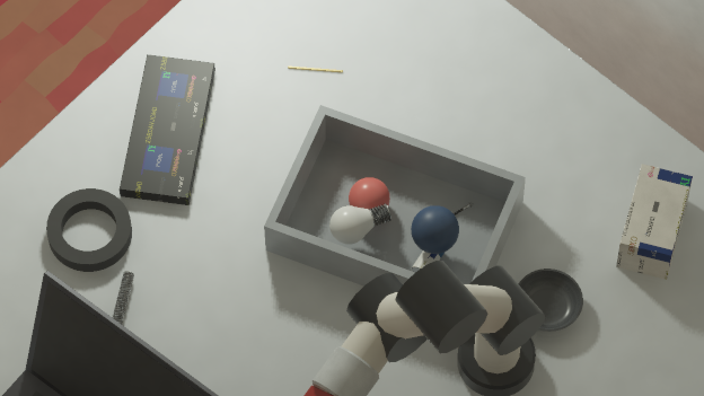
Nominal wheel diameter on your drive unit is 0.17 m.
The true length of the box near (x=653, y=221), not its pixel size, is 0.14 m.
